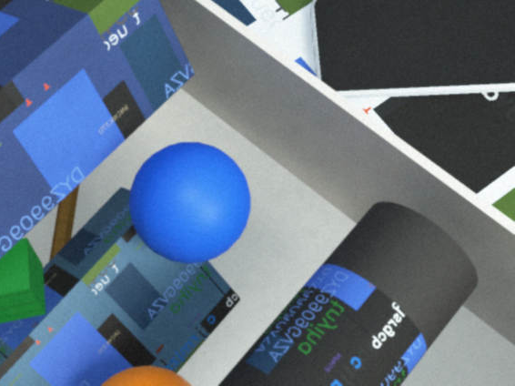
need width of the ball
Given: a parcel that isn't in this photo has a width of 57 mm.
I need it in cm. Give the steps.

Distance ~ 42.5 cm
Opposite edges: (129, 203), (249, 203)
Size in pixels = 249 - 129 = 120 px
Focal length ~ 940 px
True size = distance * size in pixels / focal length = 42.5 * 120 / 940 = 5.4 cm
